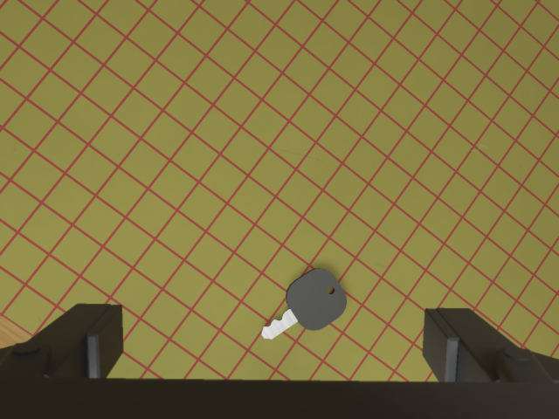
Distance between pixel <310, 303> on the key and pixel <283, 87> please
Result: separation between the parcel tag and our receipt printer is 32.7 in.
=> My estimate is 4.3 in.
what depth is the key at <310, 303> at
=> Looks like 11.1 in.
